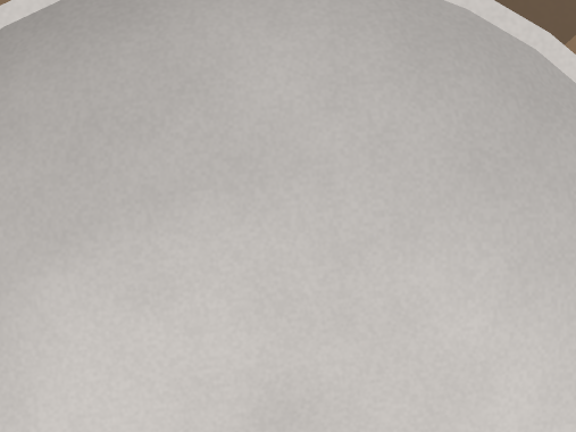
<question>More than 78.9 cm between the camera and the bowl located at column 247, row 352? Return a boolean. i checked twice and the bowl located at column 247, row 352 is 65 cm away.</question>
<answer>false</answer>
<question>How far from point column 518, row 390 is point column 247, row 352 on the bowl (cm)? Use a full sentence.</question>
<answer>The straight-line distance between point column 247, row 352 on the bowl and point column 518, row 390 is 4.4 cm.</answer>
